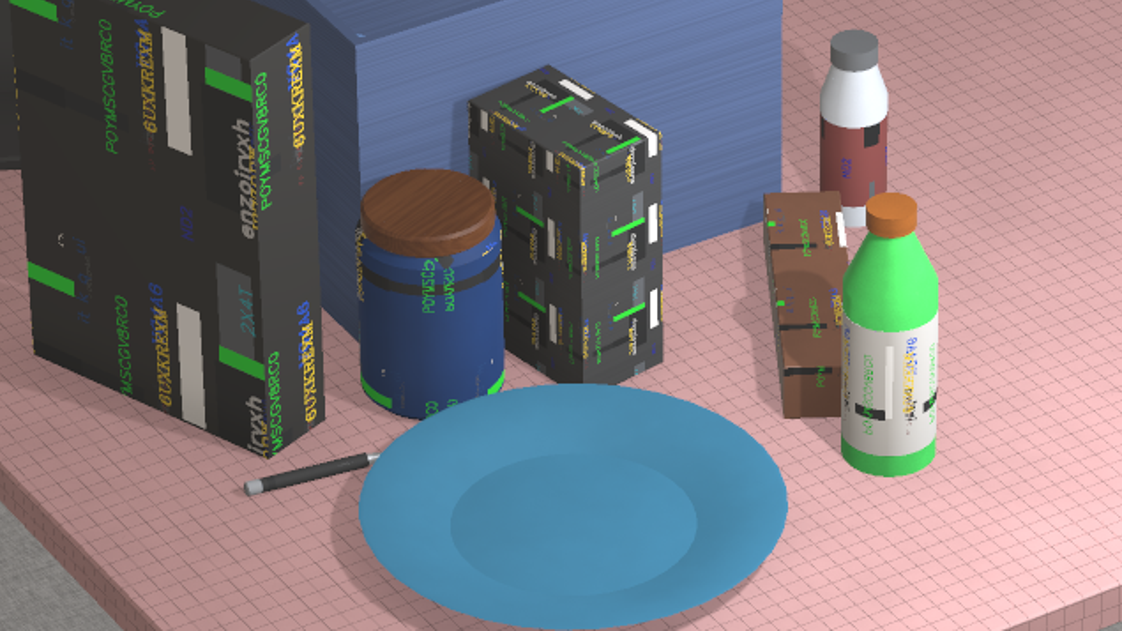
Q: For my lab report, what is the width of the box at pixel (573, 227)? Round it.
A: Roughly 10 centimeters.
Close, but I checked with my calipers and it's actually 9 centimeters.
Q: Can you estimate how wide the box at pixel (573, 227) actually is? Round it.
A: 9 centimeters.
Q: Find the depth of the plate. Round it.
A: Roughly 374 centimeters.
